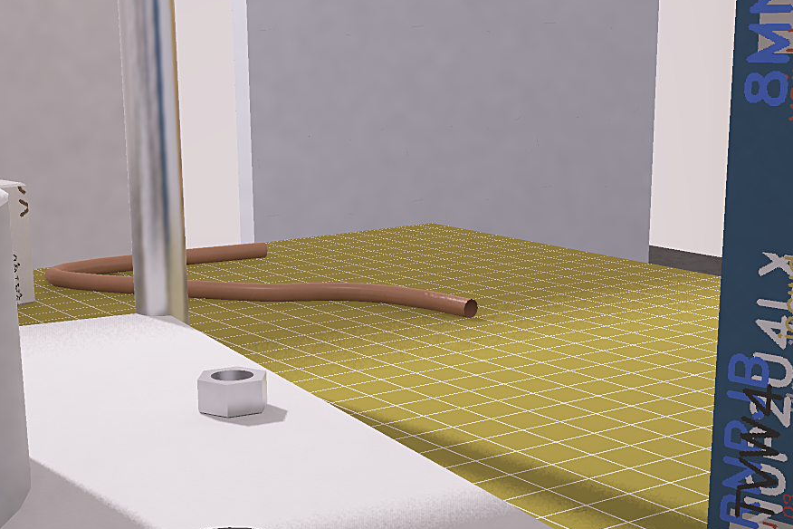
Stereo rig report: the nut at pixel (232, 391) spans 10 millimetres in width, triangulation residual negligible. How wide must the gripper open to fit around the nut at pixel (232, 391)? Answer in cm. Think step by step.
Actual size: about 1.0 cm (from the question)
No estimate is needed, so the answer is 1.0 cm.
